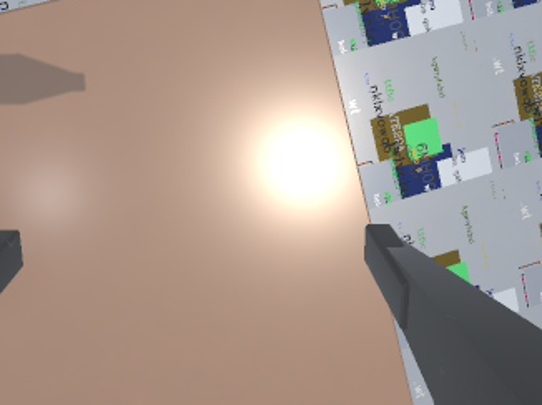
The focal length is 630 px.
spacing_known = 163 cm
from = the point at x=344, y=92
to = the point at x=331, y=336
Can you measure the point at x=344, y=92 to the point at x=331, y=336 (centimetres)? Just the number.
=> 163
